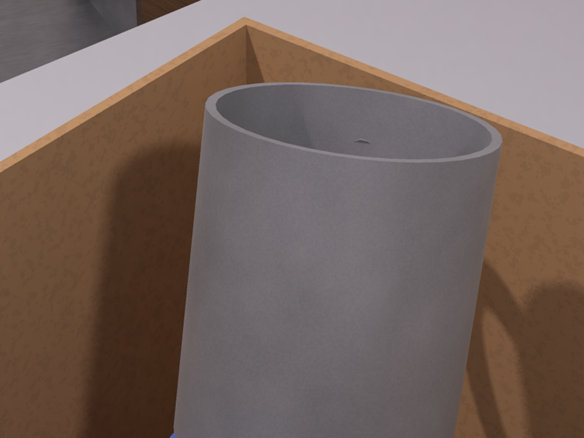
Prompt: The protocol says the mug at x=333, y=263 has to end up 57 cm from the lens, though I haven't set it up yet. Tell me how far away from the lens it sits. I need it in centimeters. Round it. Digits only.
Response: 41

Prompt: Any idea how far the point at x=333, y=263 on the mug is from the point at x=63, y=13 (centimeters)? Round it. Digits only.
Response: 157

